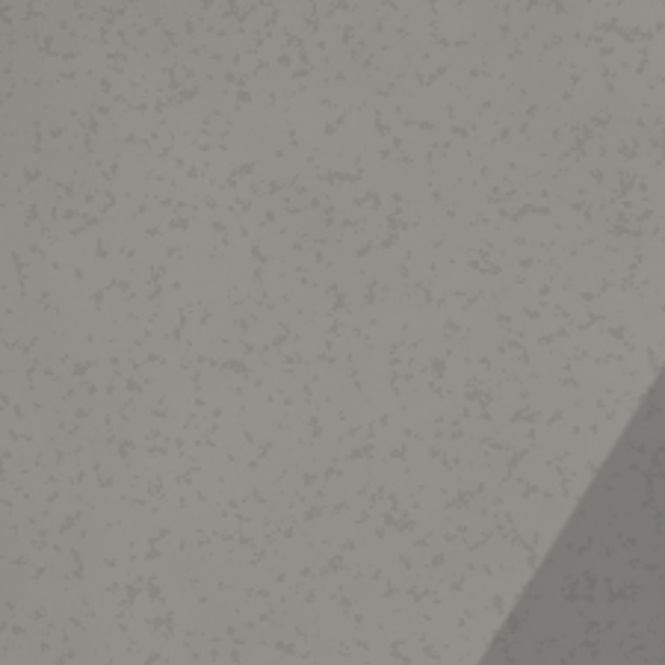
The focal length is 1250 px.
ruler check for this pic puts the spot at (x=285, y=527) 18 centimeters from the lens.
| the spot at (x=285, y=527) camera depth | 18 centimeters |
